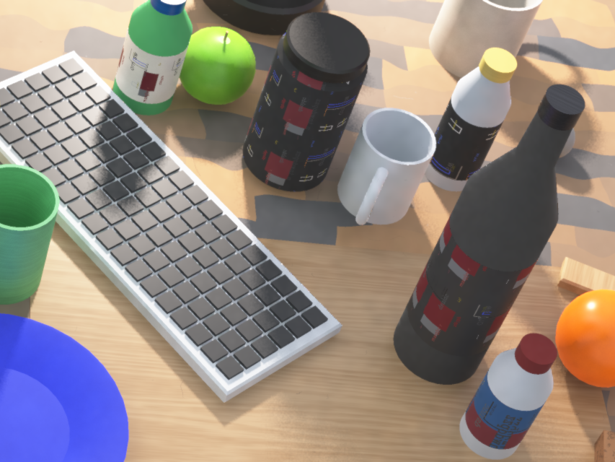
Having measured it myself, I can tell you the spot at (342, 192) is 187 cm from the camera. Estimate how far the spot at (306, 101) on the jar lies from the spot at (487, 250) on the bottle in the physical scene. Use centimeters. 26
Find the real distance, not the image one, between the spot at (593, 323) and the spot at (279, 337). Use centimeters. 30
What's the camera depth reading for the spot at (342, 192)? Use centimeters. 187
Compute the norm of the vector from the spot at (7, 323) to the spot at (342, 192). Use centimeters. 40
